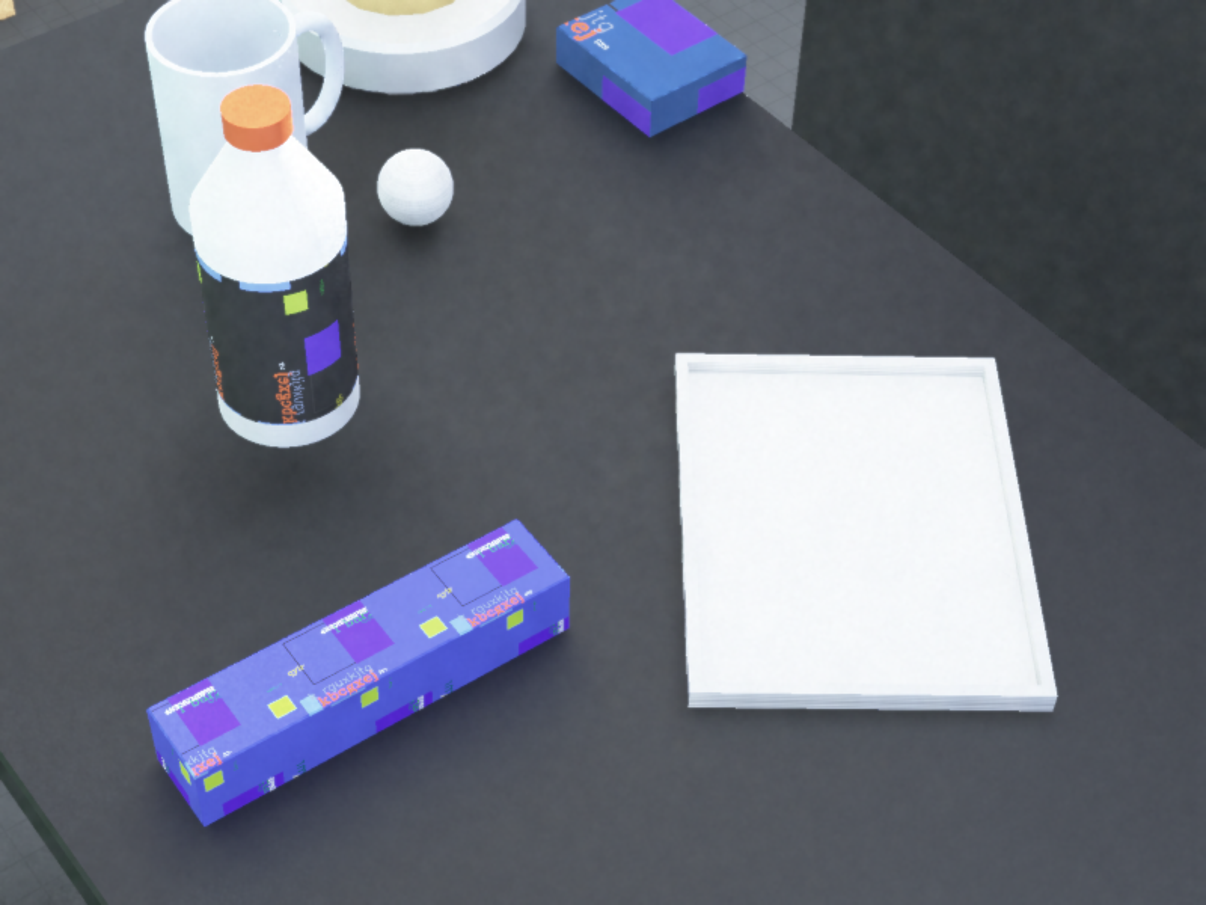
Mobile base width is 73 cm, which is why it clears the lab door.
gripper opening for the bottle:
6.6 cm
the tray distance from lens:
98.7 cm
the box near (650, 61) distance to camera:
119.1 cm
